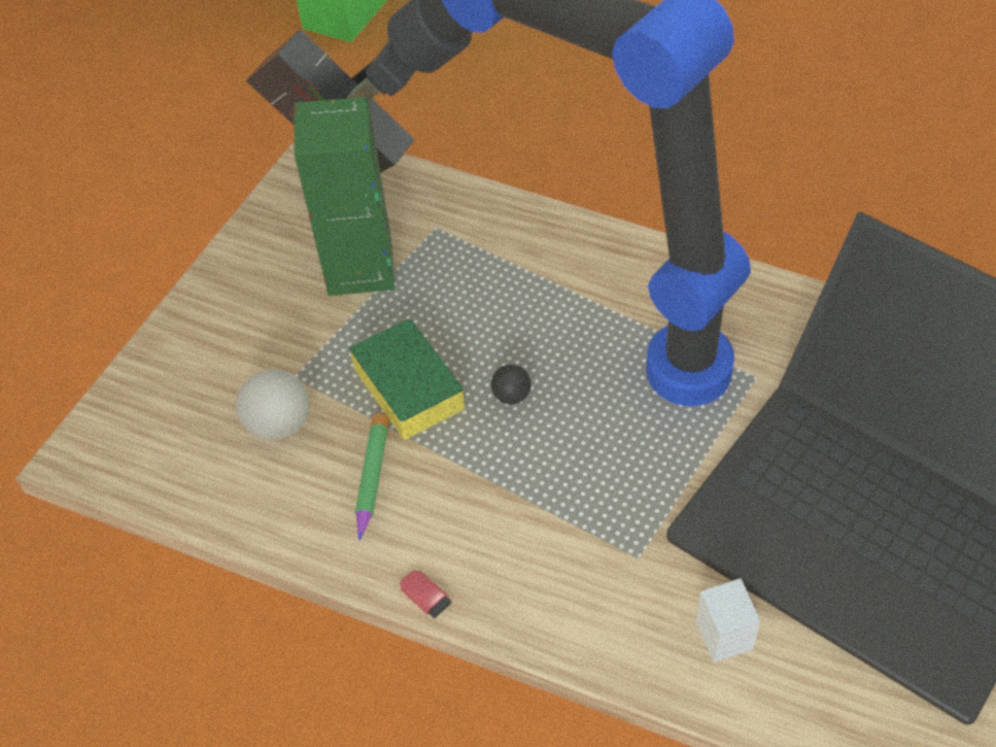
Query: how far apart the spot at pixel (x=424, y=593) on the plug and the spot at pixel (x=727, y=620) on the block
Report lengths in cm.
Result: 26.8 cm.
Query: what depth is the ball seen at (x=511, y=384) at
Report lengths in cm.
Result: 121.5 cm.
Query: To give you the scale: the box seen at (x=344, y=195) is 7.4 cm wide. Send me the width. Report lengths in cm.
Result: 7.4 cm.
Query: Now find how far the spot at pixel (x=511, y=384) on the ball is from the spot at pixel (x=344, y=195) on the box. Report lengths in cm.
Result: 24.3 cm.
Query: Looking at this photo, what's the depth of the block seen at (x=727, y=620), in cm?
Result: 105.7 cm.
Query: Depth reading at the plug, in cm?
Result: 111 cm.
